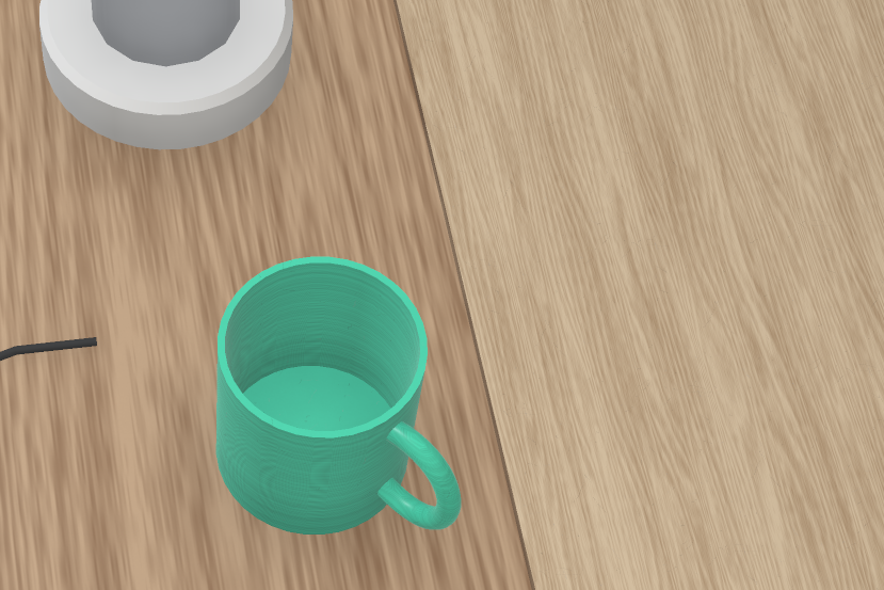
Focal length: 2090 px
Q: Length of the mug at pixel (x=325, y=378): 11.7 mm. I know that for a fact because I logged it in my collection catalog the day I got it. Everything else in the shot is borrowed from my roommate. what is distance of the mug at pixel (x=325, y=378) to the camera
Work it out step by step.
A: 11.7 mm can't be right, so I'll go by the picture.
Actual size ≈ 11.7 cm
Endpoints: (330, 257), (341, 530)
Apparent size = √((341 − 330)² + (530 − 257)²) = 273 px
Depth = focal length × actual size ÷ apparent size = 2090 × 11.7 ÷ 273 = 89.6 cm
